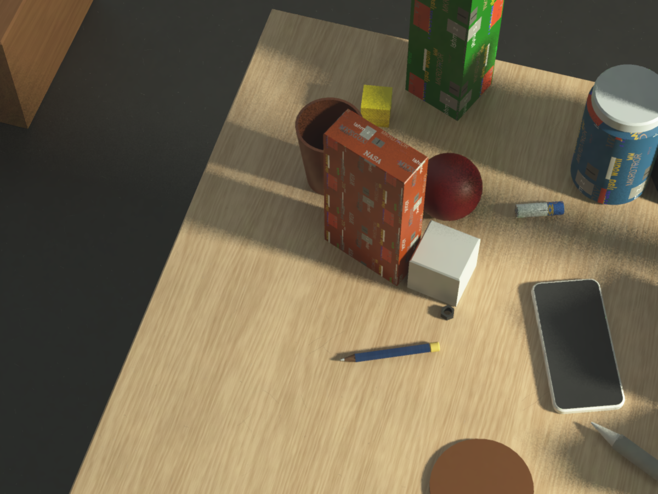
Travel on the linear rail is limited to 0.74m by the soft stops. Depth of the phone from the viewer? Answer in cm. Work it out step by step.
Physical size ≈ 7.1 cm
Edge pixels: (542, 352), (611, 339)
Size in the image = √((611 - 542)² + (352 - 339)²) = 70 px
Focal length ≈ 1420 px
Distance from the camera = focal length × physical size / size in the image = 1420 × 7.1 / 70 = 144.0 cm
